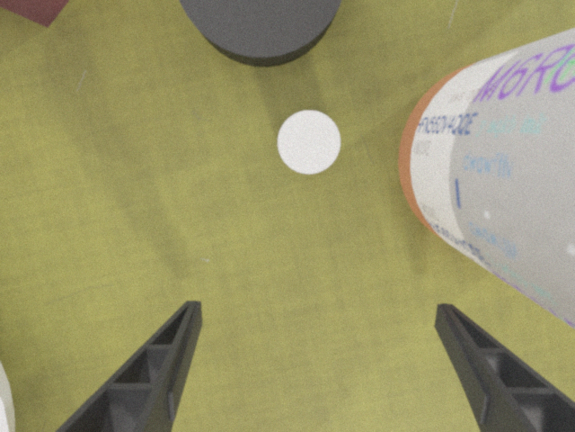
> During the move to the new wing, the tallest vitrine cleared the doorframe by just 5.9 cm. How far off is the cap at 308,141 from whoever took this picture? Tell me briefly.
13.8 cm.
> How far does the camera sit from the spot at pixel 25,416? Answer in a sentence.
I'd say 16.8 cm.
